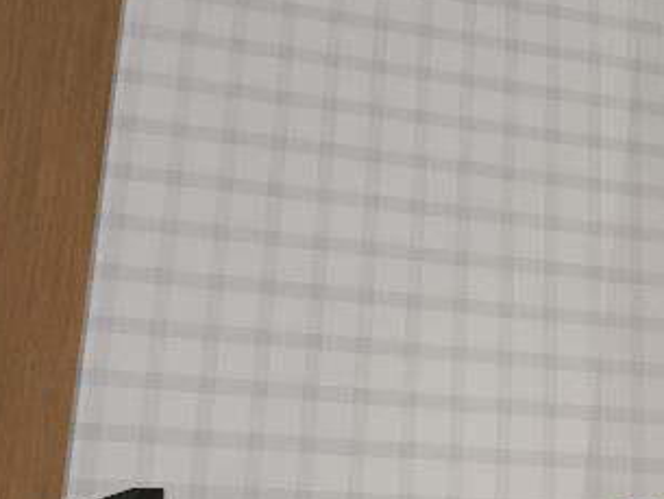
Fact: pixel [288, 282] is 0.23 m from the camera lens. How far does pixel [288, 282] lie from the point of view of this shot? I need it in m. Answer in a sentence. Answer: Pixel [288, 282] sits 0.23 m from the camera.
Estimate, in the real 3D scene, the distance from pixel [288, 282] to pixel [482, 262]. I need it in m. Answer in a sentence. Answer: The distance from pixel [288, 282] to pixel [482, 262] is 0.056 m.
